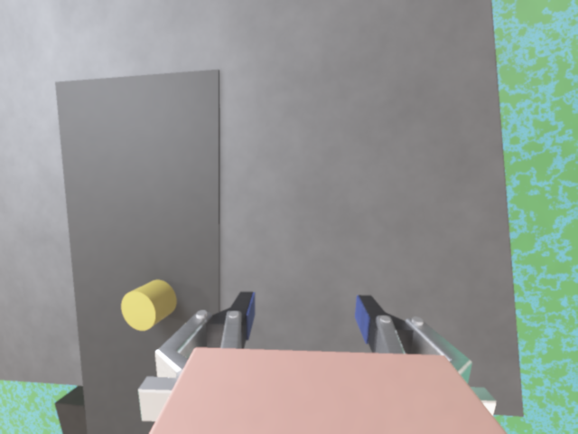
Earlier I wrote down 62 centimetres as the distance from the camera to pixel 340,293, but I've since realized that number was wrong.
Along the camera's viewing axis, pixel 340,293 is 30 centimetres out.
